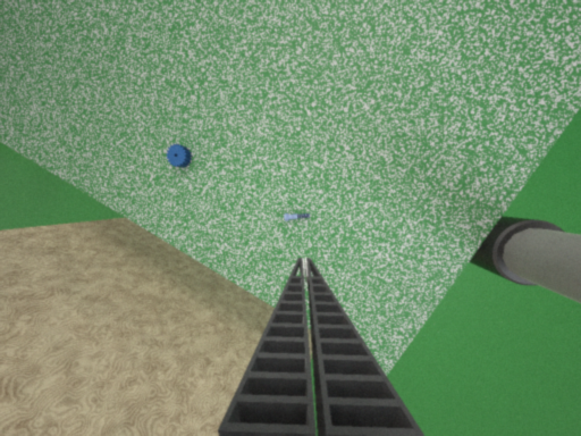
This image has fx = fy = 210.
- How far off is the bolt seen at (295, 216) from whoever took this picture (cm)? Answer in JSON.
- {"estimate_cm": 33.2}
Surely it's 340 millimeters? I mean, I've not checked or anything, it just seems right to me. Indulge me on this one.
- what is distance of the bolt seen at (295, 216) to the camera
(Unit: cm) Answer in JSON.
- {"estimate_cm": 33.2}
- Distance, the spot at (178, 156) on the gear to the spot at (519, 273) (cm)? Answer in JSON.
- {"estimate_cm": 51.9}
